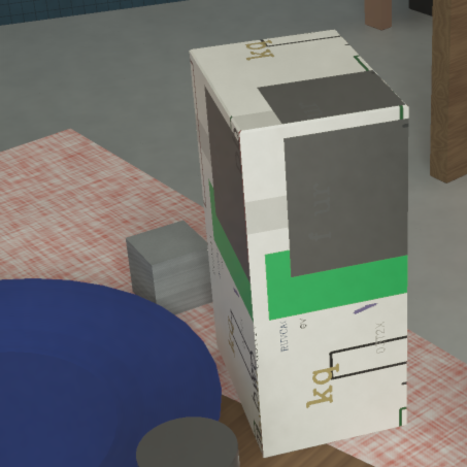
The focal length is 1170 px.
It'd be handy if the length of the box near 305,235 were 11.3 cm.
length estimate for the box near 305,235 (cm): 18.1
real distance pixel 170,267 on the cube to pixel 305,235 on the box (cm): 15.4
